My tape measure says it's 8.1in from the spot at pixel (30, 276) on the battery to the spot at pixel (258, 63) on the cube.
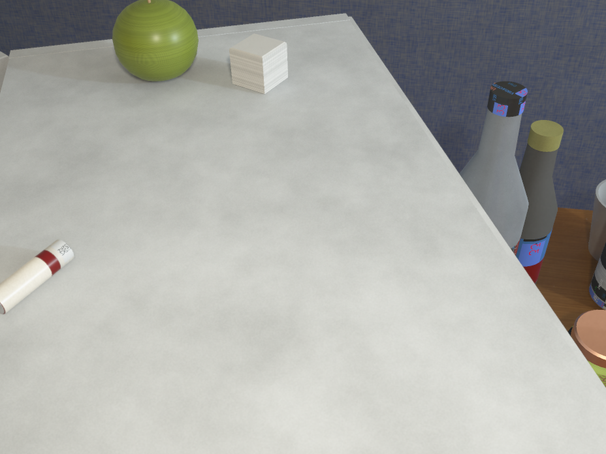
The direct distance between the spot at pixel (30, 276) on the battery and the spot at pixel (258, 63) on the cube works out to 8.1in.
